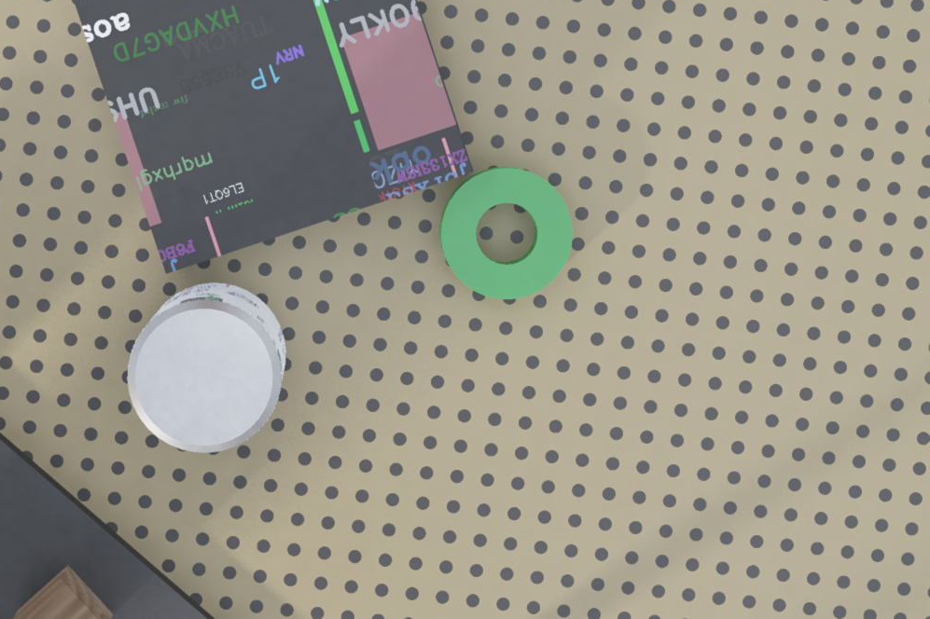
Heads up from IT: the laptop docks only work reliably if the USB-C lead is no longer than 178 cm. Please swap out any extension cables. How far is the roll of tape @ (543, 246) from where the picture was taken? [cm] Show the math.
Physical size: about 6.9 cm
Opposite edges: (459, 185), (553, 279)
Size in pixels = sqrt((553 - 459)^2 + (279 - 185)^2) = 133 px
Focal length: about 2460 px
Distance = focal length * physical size / size in pixels = 2460 * 6.9 / 133 = 127.6 cm
